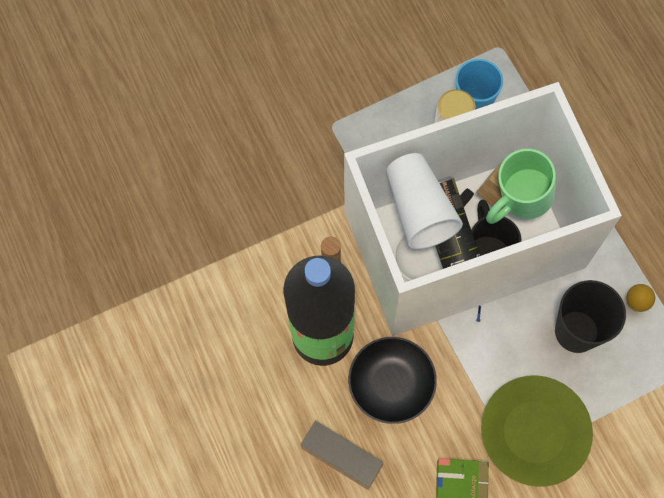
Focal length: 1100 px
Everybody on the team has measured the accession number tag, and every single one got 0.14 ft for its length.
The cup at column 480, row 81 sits 5.4 ft from the camera.
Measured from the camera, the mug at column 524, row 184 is 4.9 ft away.
